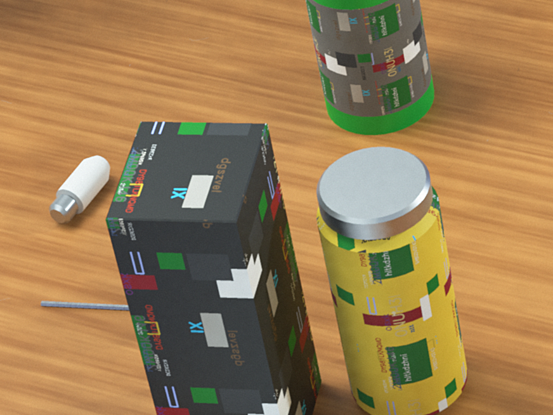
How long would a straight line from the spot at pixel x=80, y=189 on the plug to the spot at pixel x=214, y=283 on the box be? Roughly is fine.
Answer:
Approximately 1 ft.
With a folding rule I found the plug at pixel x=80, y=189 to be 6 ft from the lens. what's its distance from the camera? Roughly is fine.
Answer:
6 ft.
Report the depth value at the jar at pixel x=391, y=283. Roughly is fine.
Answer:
Approximately 5 ft.
